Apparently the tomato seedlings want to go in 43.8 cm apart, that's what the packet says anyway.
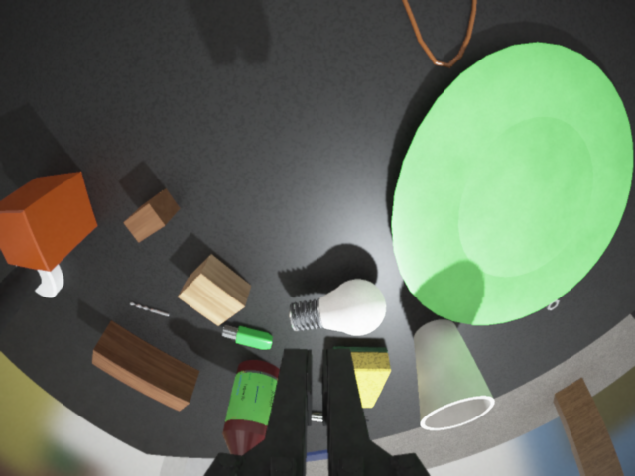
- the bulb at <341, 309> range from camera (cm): 21.5
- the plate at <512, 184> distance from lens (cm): 18.9
